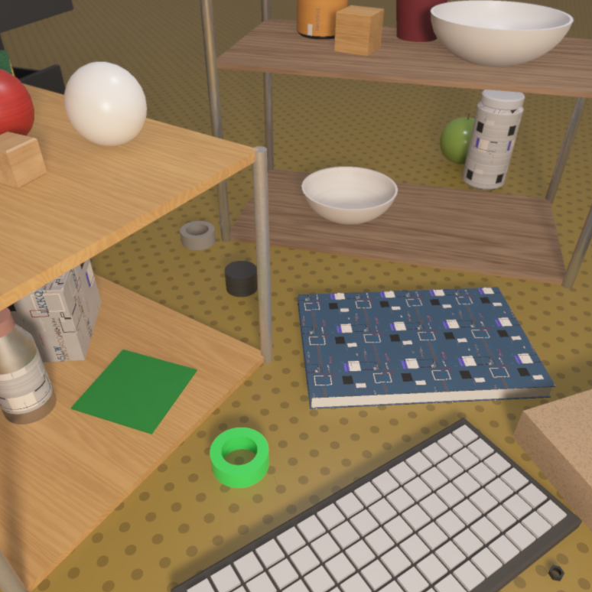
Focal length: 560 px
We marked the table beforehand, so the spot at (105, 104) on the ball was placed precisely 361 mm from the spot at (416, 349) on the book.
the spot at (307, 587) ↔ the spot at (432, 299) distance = 358 mm
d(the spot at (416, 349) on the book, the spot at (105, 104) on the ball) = 361 mm
